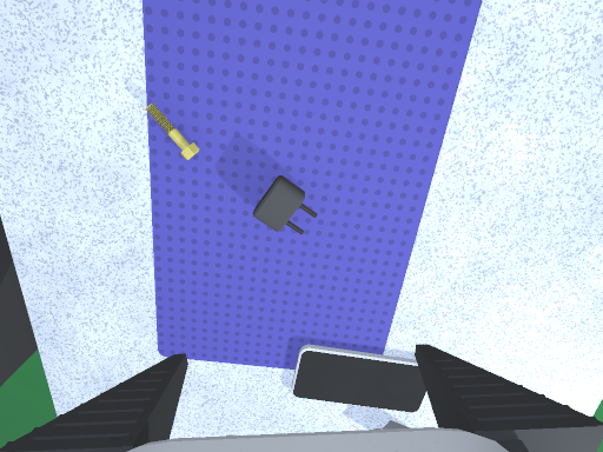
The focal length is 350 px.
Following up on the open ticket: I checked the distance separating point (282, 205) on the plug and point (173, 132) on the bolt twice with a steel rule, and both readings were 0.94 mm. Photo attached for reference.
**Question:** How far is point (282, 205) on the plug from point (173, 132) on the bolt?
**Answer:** Roughly 99 mm. The 0.94 mm figure must have the wrong number or unit.

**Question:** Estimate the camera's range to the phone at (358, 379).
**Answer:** Approximately 360 mm

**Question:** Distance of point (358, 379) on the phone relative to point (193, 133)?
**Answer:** Approximately 289 mm

